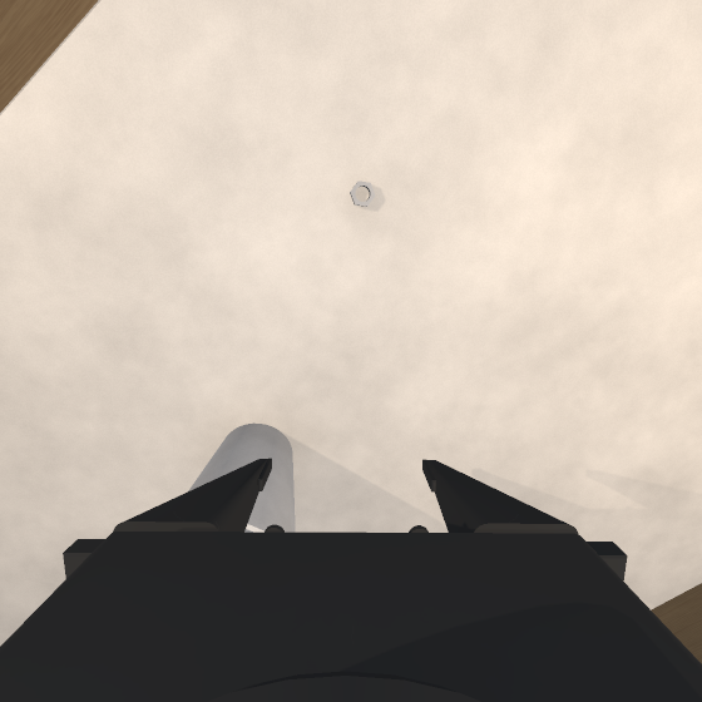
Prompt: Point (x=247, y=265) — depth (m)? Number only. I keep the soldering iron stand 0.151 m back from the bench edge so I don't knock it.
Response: 0.235

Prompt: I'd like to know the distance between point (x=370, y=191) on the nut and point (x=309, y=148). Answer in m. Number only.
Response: 0.042

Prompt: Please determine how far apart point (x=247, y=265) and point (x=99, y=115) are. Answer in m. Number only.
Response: 0.107

